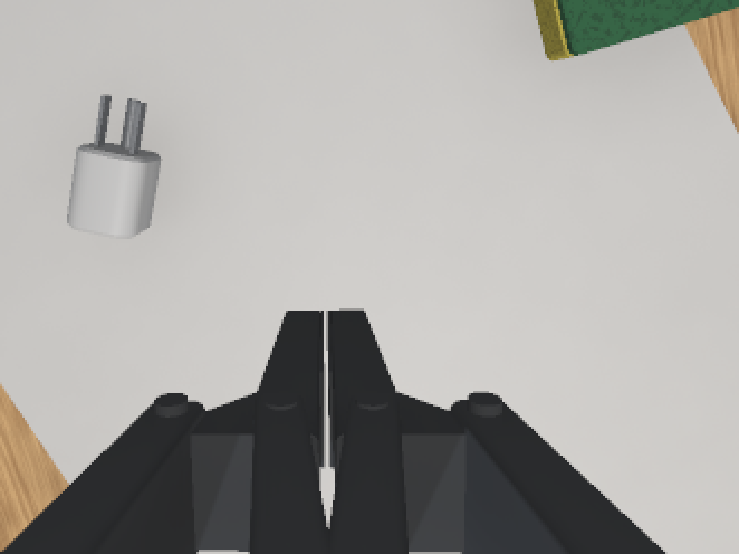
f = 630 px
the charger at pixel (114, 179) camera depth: 20.3 cm.
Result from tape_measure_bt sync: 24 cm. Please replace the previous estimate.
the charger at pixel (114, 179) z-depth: 24 cm.
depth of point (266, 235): 28.5 cm.
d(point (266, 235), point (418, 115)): 8.6 cm.
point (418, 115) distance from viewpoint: 27.6 cm.
